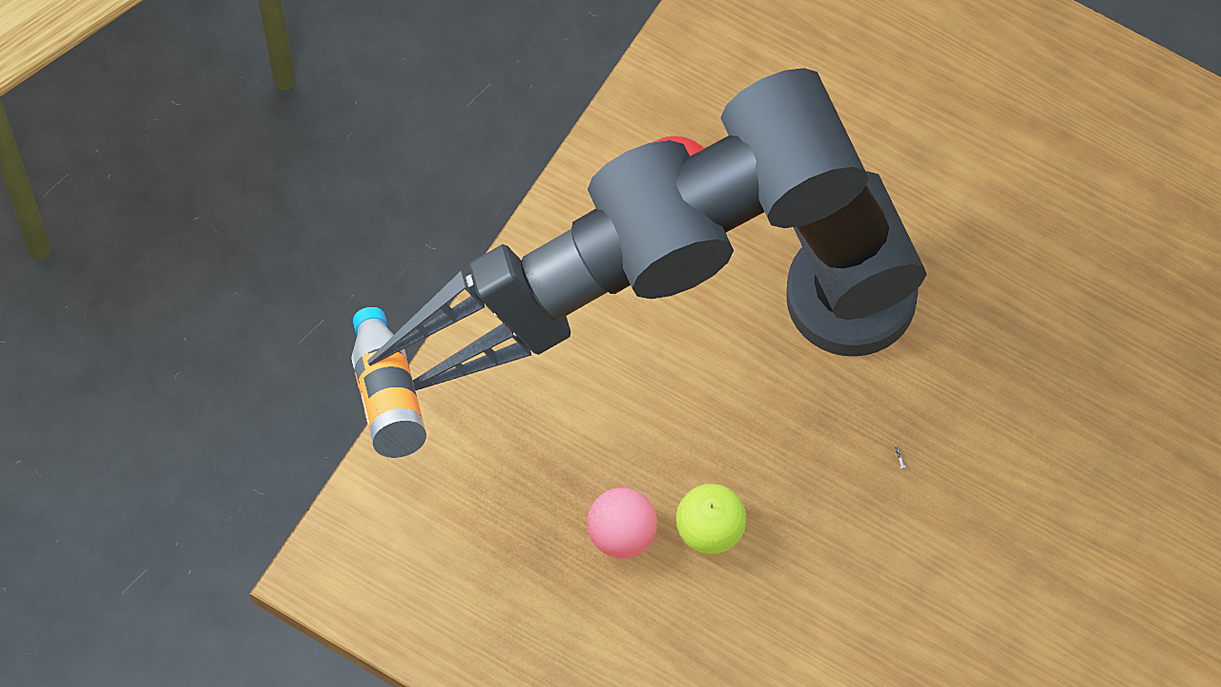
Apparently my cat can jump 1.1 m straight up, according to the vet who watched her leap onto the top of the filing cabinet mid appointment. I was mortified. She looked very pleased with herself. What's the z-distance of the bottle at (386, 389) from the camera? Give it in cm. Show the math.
Actual size ≈ 4.8 cm
Opposite edges: (358, 388), (410, 375)
Size in pixels = √((410 - 358)² + (388 - 375)²) = 54 px
Focal length ≈ 3860 px
Depth = focal length × actual size / size in pixels = 3860 × 4.8 / 54 = 343.1 cm
